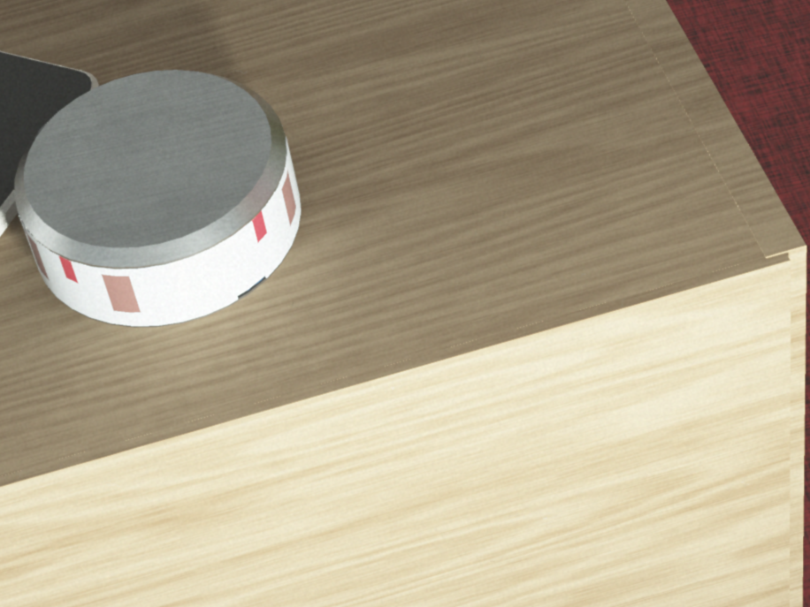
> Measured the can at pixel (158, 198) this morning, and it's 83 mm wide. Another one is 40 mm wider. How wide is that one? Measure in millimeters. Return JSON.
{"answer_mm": 123}
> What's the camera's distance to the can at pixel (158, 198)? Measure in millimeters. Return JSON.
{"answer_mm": 653}
